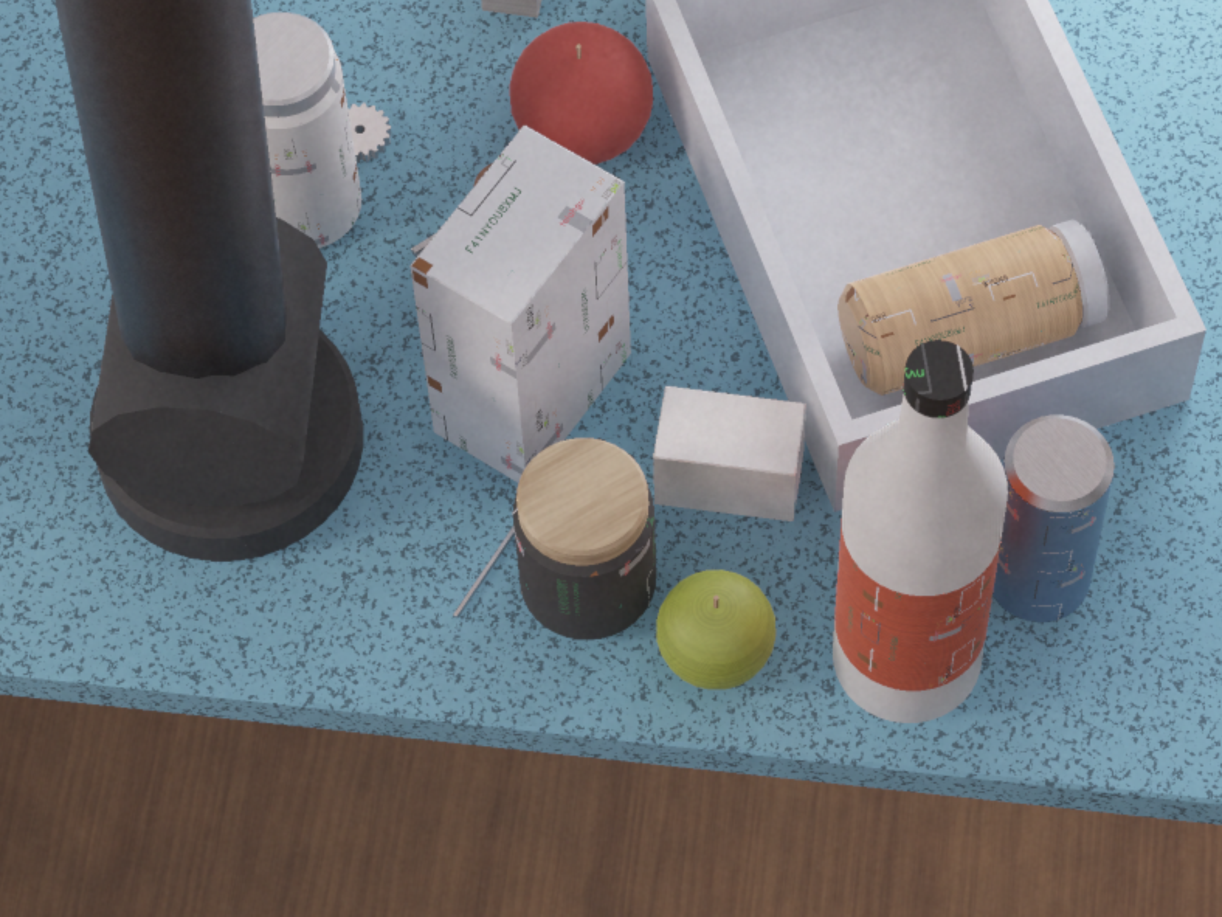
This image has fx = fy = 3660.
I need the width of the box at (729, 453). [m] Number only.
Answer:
0.07
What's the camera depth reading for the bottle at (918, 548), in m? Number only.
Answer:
1.68
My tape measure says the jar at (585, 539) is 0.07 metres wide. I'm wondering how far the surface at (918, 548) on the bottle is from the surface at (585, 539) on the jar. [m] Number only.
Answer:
0.19
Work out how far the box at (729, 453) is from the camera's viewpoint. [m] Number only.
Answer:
1.87
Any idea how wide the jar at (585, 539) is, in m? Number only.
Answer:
0.07
